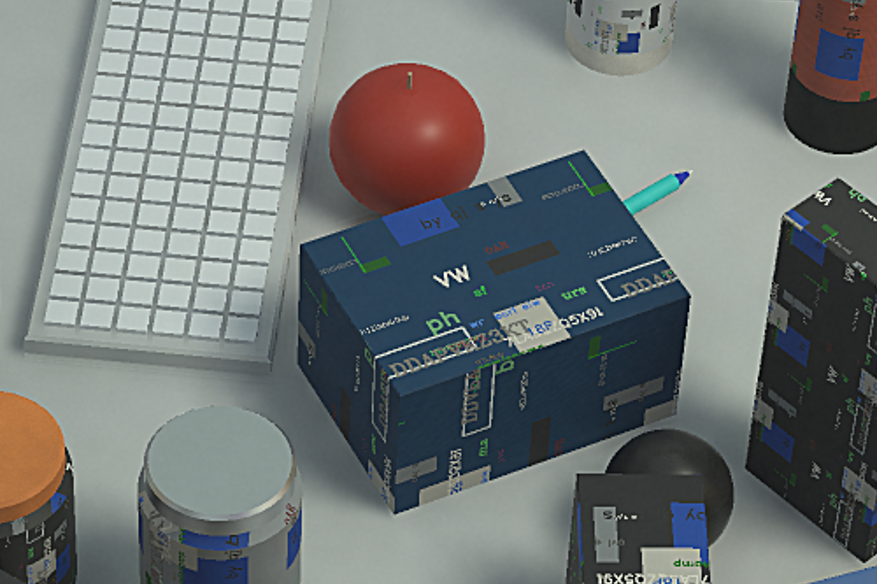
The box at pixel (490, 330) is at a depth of 2 metres.
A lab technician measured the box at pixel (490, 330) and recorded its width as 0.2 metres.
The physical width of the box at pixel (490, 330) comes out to 0.2 metres.
